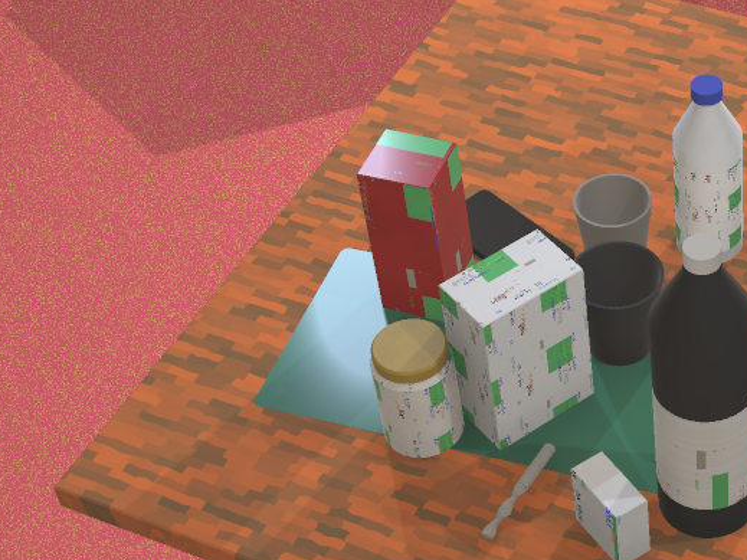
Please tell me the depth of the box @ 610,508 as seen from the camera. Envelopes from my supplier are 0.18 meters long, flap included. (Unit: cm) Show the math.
Physical size ≈ 9.7 cm
Edges: (574, 468), (648, 551)
Apparent size = √((648 − 574)² + (551 − 468)²) = 111 px
Focal length ≈ 1930 px
Distance from the camera = focal length × physical size / apparent size = 1930 × 9.7 / 111 = 168.7 cm
